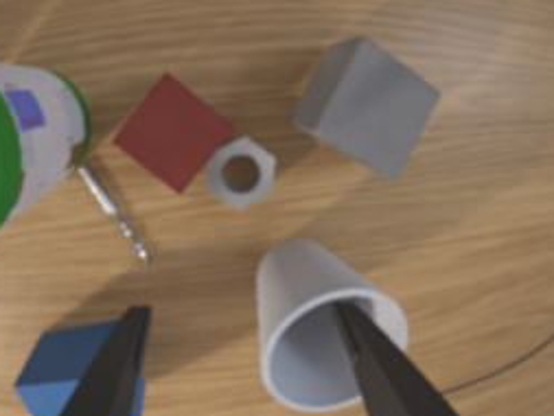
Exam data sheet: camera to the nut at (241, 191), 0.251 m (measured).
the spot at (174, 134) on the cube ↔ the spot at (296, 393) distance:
0.16 m
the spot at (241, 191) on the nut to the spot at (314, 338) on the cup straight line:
0.112 m
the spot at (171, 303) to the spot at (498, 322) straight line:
0.322 m
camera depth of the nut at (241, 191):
0.251 m
